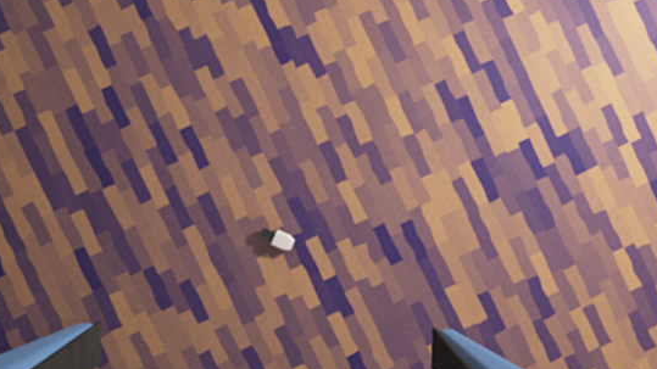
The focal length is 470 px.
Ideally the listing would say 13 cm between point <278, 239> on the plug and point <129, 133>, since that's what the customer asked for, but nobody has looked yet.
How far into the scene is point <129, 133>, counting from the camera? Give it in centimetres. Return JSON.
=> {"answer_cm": 43}
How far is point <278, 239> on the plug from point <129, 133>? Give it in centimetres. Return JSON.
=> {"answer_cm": 17}
